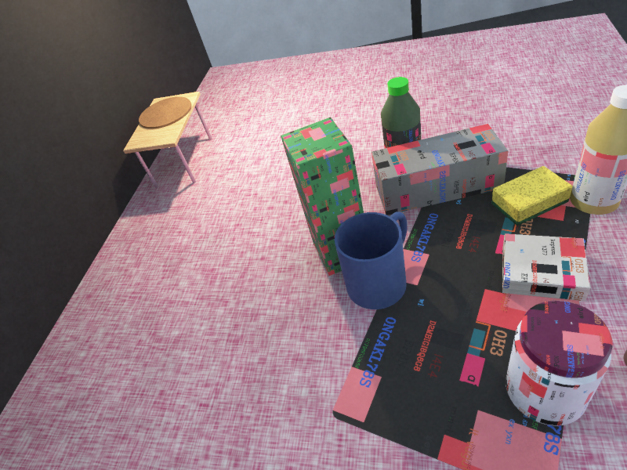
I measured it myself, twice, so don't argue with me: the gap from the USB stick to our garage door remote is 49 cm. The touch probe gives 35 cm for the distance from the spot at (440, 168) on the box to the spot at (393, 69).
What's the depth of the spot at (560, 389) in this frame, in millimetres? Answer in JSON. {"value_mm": 301}
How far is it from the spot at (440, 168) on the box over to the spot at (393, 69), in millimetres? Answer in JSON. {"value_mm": 350}
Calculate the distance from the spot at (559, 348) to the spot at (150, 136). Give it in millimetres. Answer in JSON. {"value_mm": 550}
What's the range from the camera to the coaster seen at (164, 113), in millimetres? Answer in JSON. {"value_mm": 659}
